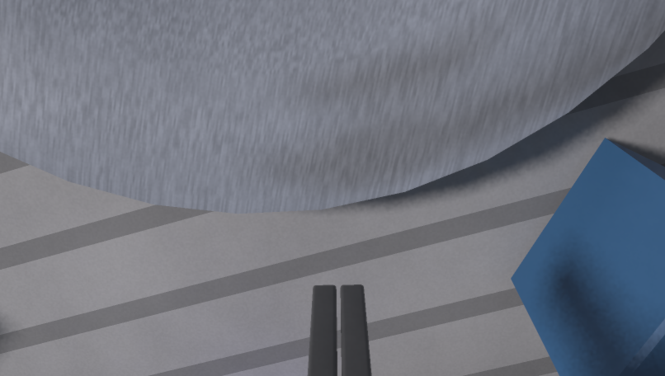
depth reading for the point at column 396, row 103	5.2 inches
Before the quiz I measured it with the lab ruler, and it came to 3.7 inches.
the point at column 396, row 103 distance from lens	3.7 inches
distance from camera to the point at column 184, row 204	3.9 inches
